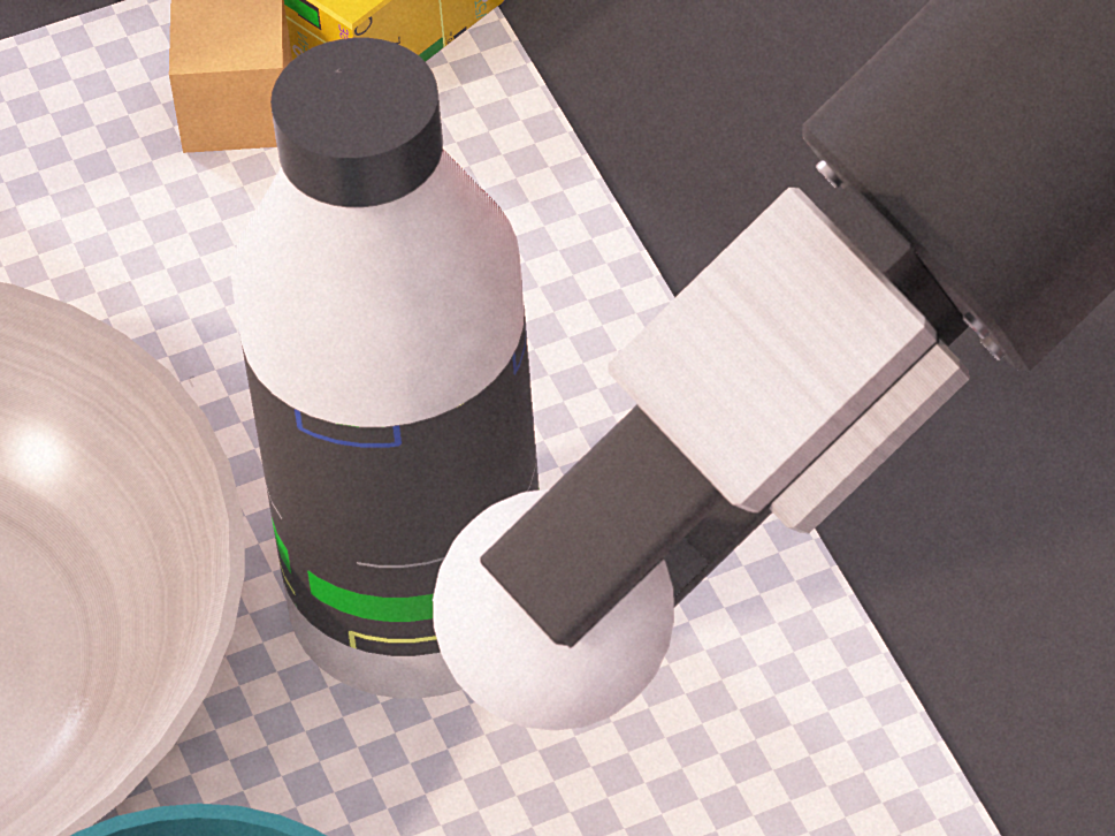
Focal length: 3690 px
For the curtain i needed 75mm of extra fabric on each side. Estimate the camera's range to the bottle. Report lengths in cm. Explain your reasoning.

Actual span ≈ 5.3 cm
Edges: (250, 390), (527, 345)
Apparent span = √((527 - 250)² + (390 - 345)²) = 281 px
Distance = focal length · actual span / apparent span = 3690 · 5.3 / 281 = 69.6 cm
